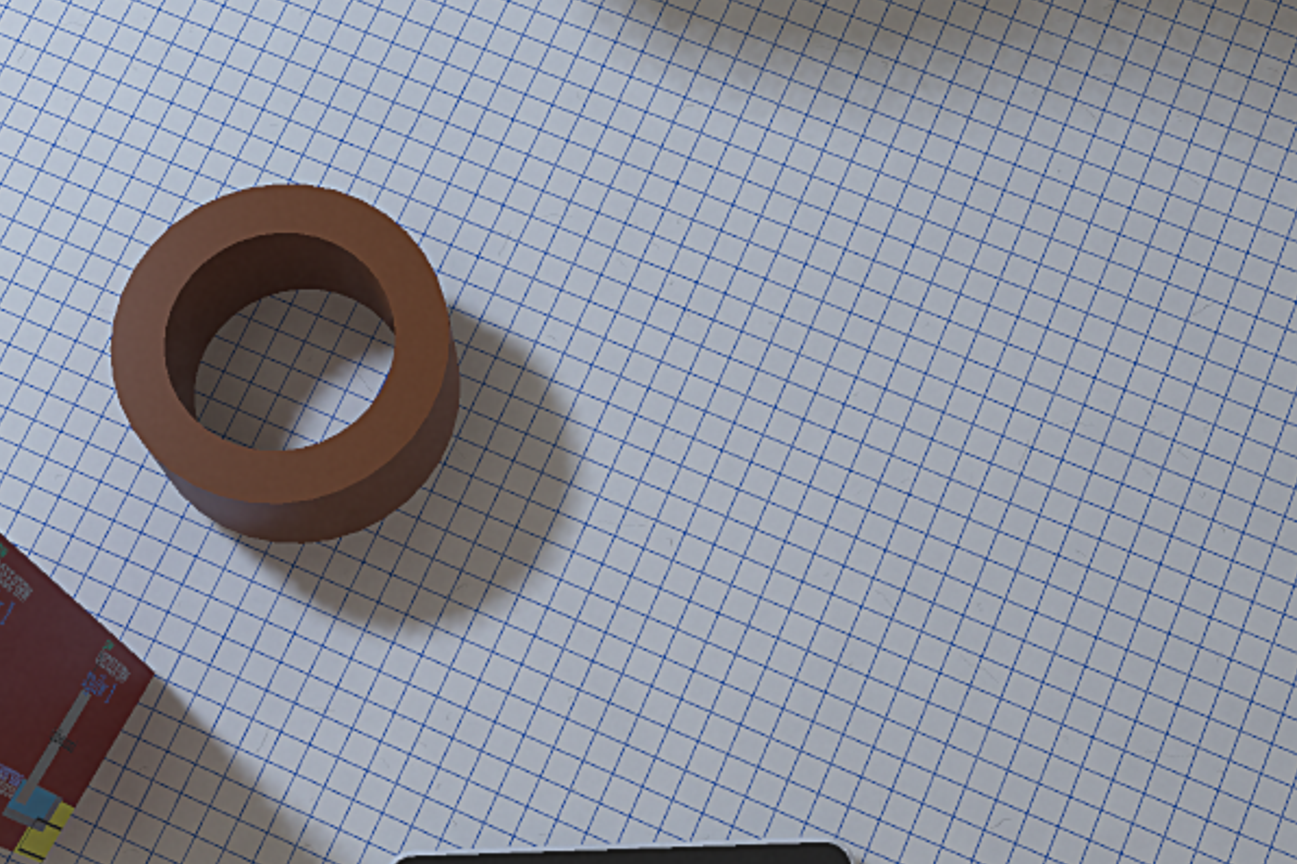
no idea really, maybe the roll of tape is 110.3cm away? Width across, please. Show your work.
Depth ≈ 64.0 cm
Opposite edges: (139, 438), (441, 288)
Apparent span = sqrt((441 - 139)^2 + (438 - 288)^2) = 337 px
Focal length ≈ 1970 px
Physical span = depth * apparent span / focal length = 64.0 * 337 / 1970 = 10.9 cm
